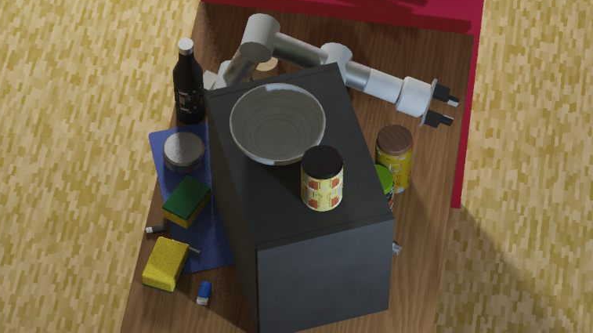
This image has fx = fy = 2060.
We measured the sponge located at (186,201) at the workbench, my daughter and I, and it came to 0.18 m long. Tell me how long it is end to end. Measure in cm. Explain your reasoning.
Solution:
True size ≈ 18.0 cm (as stated)
So the length is 18.0 cm.
